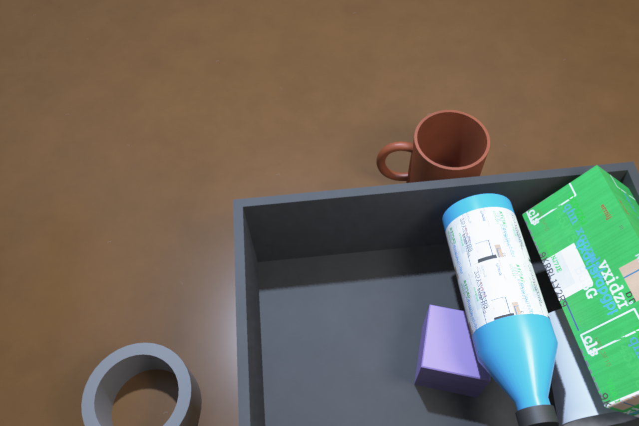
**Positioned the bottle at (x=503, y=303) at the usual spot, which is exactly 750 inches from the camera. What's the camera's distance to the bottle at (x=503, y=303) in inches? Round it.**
750 inches can't be right. It looks like about 19 inches.

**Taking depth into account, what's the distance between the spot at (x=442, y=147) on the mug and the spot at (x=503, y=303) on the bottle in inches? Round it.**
10 inches

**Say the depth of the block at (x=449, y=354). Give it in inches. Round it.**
21 inches

